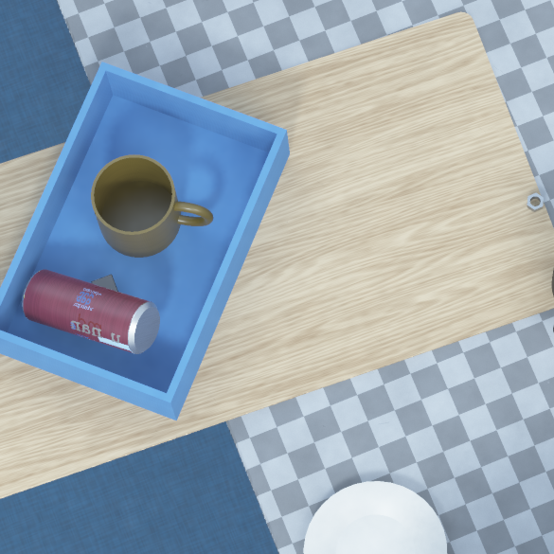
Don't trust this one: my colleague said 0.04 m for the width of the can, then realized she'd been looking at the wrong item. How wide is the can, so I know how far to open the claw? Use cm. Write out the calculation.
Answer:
Distance from the camera ~ 287.7 cm
Endpoints: (83, 336), (98, 286)
Span in pixels = sqrt((98 - 83)**2 + (336 - 286)**2) = 52 px
Focal length ~ 2940 px
True span = distance from the camera * span in pixels / focal length = 287.7 * 52 / 2940 = 5.1 cm
